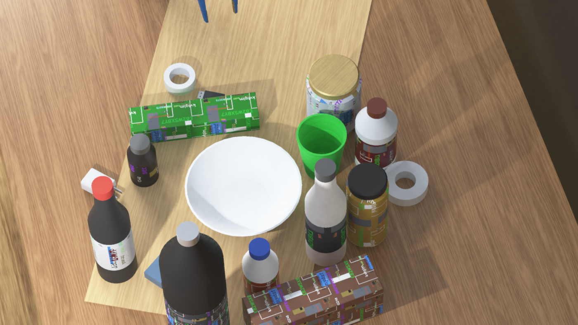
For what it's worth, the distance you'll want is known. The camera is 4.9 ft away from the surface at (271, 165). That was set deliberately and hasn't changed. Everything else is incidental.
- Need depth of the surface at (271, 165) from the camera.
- 4.9 ft
